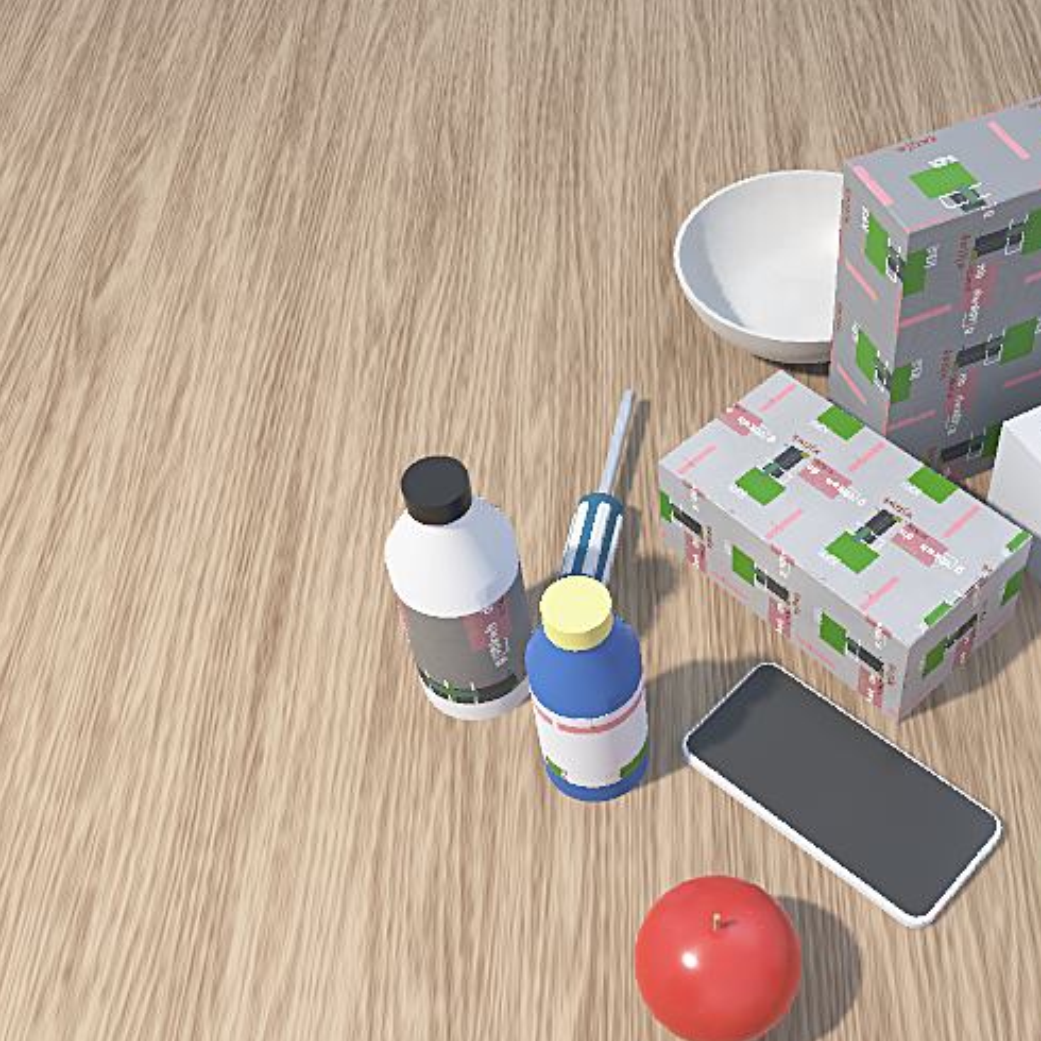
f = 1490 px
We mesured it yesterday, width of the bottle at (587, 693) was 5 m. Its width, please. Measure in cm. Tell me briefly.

That 5 m doesn't fit this picture. I'd estimate 5 centimetres.

